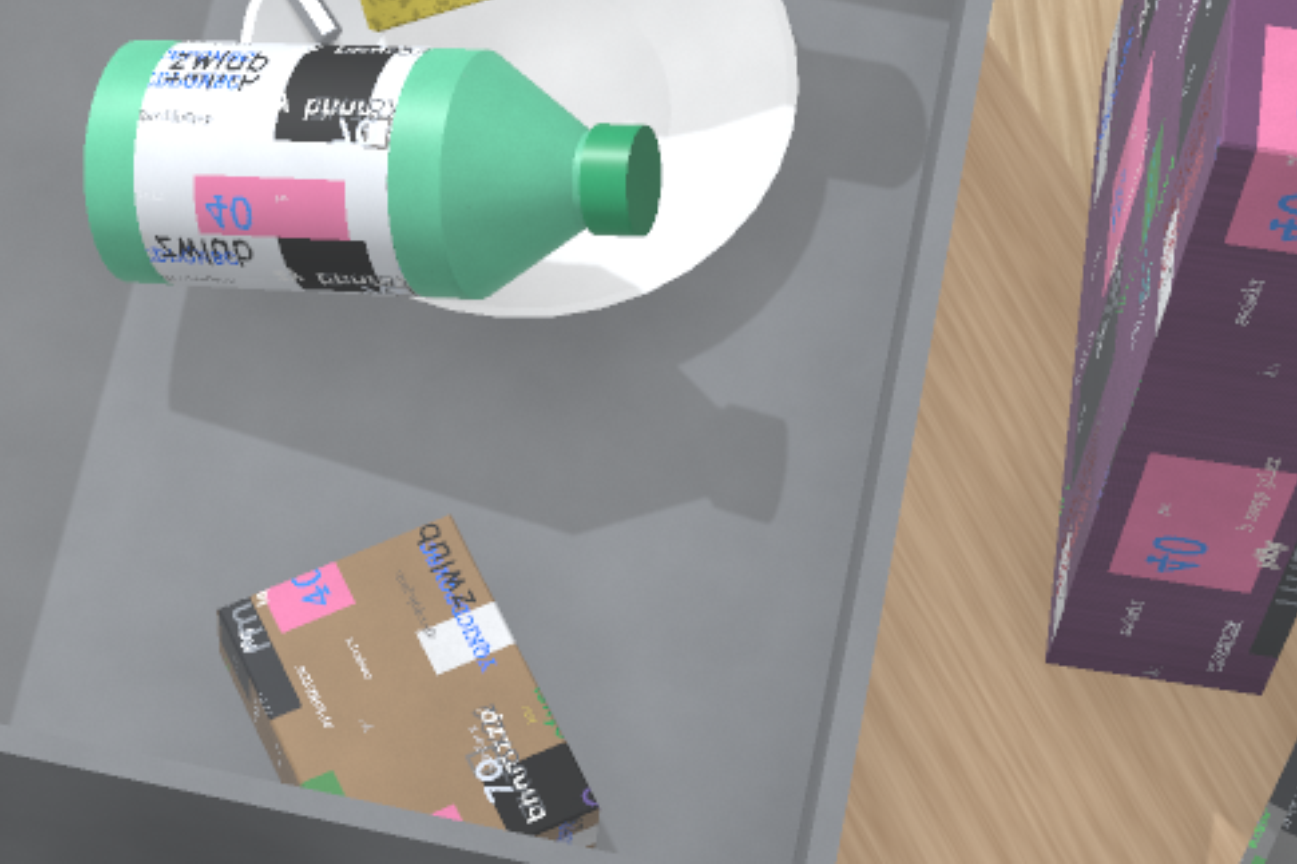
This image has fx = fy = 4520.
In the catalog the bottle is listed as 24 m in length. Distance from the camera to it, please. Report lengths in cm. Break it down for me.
24 m can't be right, so I'll go by the picture.
Physical span ≈ 15.6 cm
Endpoints: (84, 161), (658, 180)
Span in pixels = √((658 - 84)² + (180 - 161)²) = 574 px
Depth = focal length · physical span / span in pixels = 4520 · 15.6 / 574 = 122.8 cm
